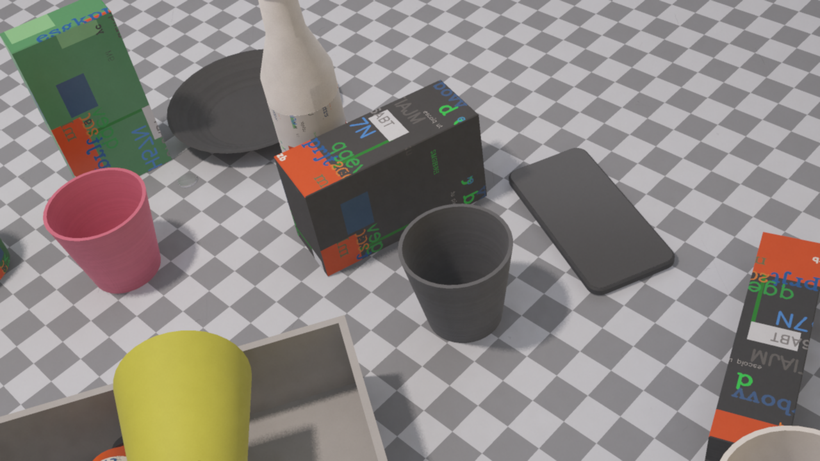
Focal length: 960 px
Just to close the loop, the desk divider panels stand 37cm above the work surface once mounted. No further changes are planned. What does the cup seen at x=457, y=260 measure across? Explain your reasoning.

Distance from the camera ≈ 70.6 cm
Edges: (415, 293), (512, 248)
Size in pixels = sqrt((512 - 415)^2 + (293 - 248)^2) = 107 px
True size = distance from the camera * size in pixels / focal length = 70.6 * 107 / 960 = 7.9 cm
